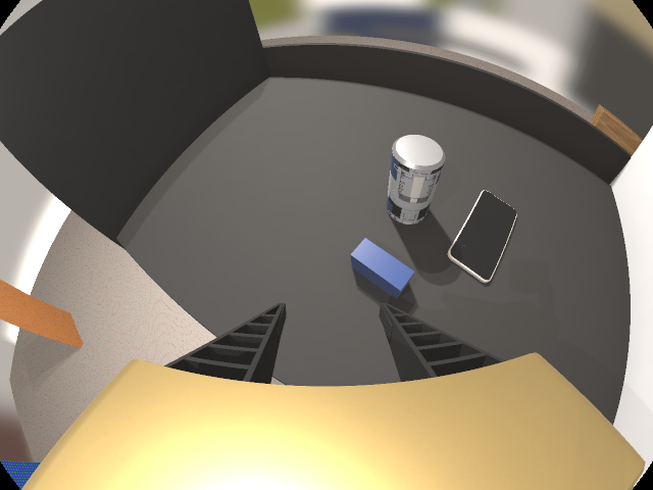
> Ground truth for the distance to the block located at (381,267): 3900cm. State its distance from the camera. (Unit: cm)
About 28.6cm, going by the photo. Is 3900cm a typo?
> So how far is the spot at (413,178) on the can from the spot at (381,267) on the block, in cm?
Approx. 11.3cm
